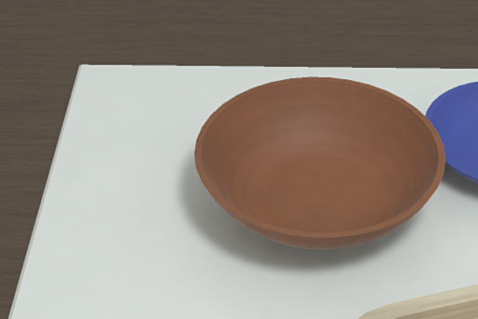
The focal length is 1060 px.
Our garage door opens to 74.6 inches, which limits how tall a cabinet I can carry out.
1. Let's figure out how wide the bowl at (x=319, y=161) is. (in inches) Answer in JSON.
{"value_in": 4.4}
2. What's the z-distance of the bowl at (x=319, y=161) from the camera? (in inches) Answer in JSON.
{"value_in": 20.2}
